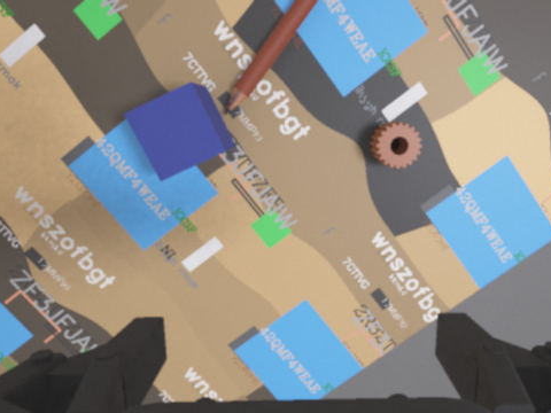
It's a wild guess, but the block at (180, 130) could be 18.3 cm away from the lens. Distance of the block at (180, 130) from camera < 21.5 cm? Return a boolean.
False

